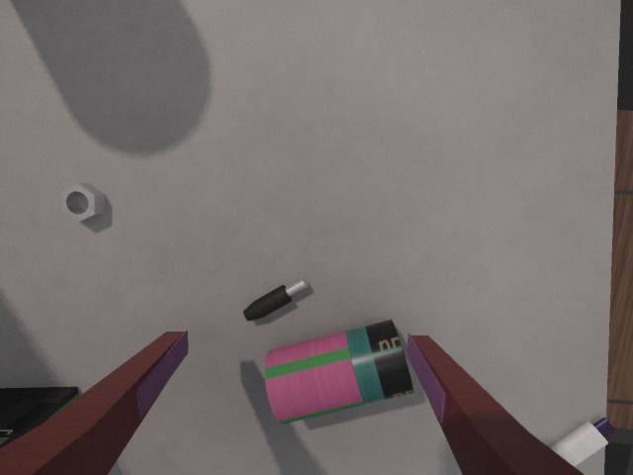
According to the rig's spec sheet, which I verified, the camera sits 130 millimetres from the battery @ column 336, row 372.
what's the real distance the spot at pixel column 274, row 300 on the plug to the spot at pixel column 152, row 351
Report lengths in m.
0.053 m.
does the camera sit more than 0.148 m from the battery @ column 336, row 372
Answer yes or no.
No.
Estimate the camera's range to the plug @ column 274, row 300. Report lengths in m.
0.147 m.
